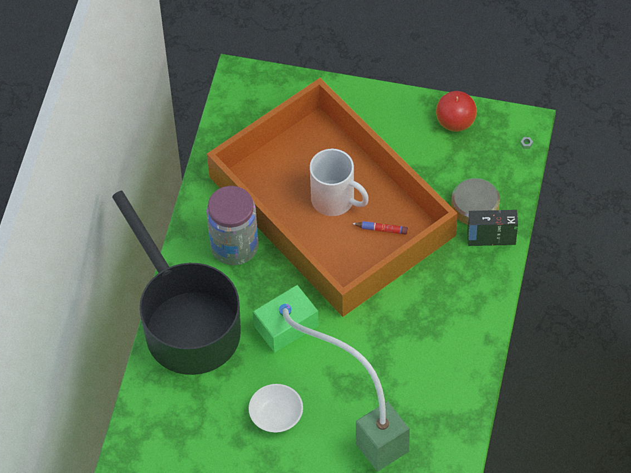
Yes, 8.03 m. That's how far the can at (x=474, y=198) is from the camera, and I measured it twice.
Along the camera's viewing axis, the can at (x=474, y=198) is 8.03 m out.
